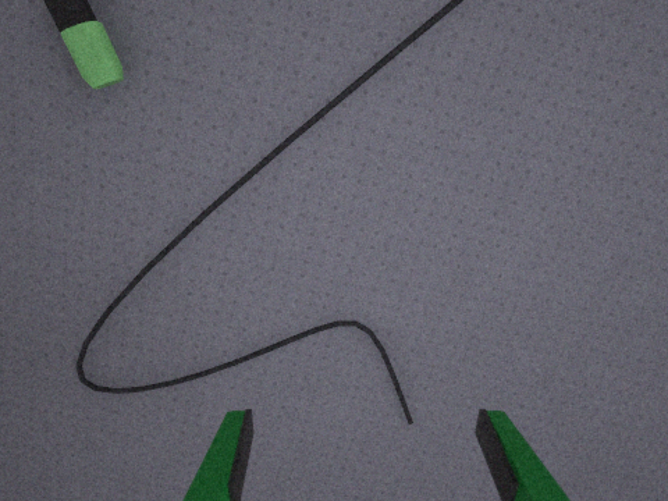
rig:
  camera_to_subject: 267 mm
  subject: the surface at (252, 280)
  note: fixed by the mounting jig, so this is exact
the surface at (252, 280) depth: 267 mm
